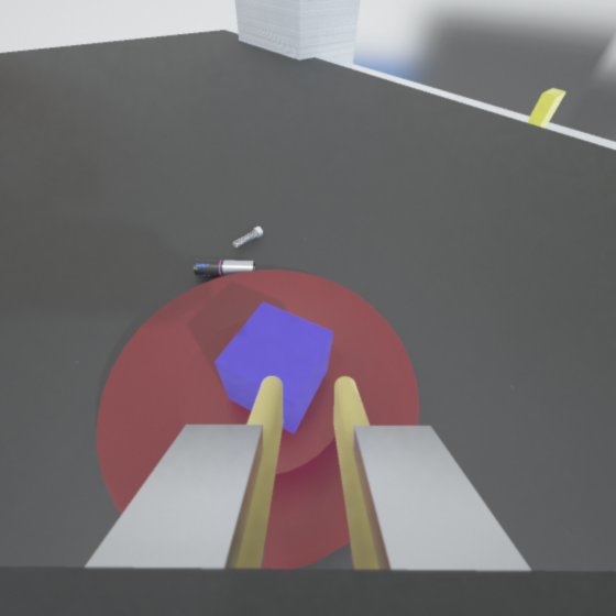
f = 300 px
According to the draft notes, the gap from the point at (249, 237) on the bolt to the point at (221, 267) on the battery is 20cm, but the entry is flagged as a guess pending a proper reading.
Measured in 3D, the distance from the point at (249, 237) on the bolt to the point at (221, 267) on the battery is 7cm.
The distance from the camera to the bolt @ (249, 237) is 38cm.
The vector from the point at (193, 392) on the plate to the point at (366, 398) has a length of 14cm.
